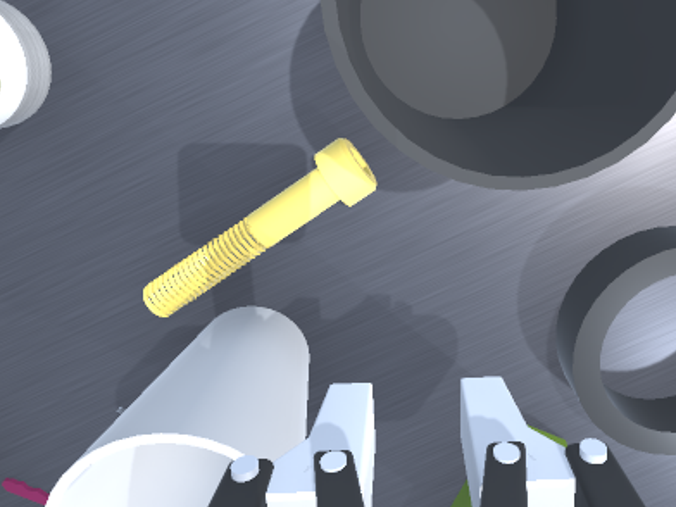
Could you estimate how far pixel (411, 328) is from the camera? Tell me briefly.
Looks like 251 mm.

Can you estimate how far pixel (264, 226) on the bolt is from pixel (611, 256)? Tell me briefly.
Approximately 145 mm.

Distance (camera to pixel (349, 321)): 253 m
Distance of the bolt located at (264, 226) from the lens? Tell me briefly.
Around 218 mm.

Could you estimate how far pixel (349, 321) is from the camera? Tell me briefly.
That 253 m doesn't fit this picture. I'd estimate 253 mm.

